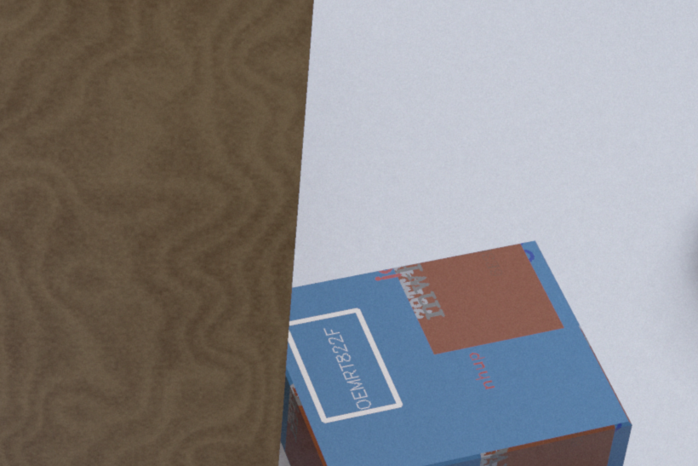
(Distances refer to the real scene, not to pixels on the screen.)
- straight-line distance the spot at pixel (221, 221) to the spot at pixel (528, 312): 32 cm
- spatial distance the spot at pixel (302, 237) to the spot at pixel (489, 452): 12 cm
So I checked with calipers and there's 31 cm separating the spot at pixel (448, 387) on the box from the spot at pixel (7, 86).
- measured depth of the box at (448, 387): 65 cm
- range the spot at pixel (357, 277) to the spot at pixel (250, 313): 29 cm
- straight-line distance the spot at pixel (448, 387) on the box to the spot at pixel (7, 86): 31 cm
